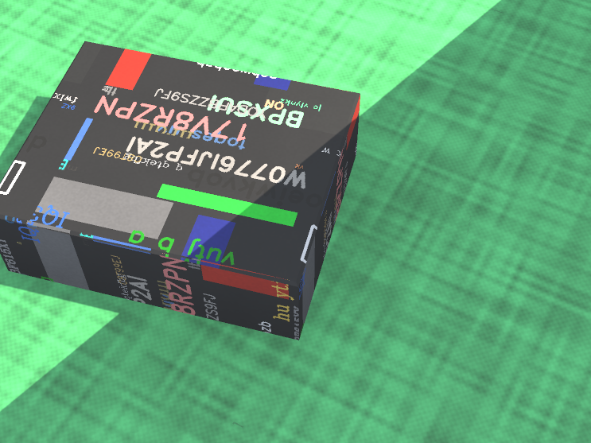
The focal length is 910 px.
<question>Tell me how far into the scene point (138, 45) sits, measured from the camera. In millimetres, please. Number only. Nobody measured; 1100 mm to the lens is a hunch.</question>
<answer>305</answer>
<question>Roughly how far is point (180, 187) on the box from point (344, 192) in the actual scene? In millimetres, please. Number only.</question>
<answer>53</answer>
